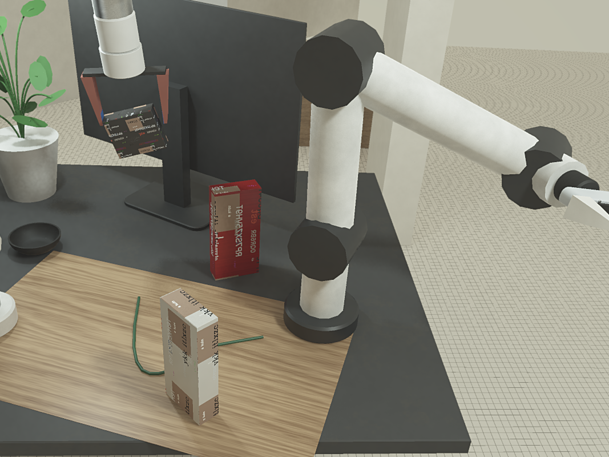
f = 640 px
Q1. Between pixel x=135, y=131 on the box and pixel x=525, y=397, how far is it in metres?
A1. 1.45

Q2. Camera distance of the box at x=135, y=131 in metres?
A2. 1.107

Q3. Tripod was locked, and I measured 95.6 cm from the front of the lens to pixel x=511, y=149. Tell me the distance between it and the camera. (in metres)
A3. 0.956

